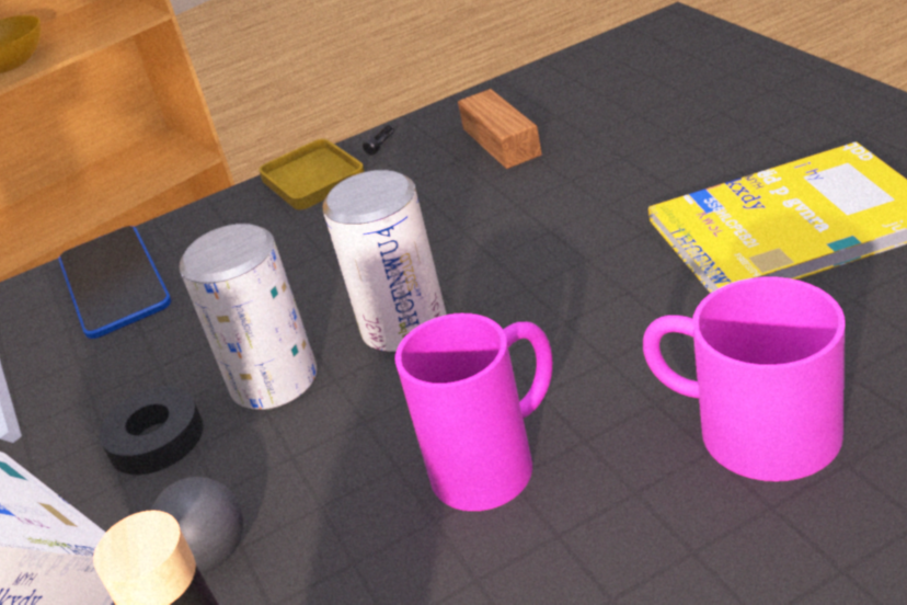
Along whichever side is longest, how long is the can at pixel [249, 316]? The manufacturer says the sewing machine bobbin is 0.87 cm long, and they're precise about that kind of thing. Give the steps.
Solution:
Depth ≈ 75.6 cm
Edges: (218, 229), (279, 406)
Span in pixels = sqrt((279 - 218)^2 + (406 - 229)^2) = 187 px
Focal length ≈ 1080 px
Actual span = depth * span in pixels / focal length = 75.6 * 187 / 1080 = 13.1 cm
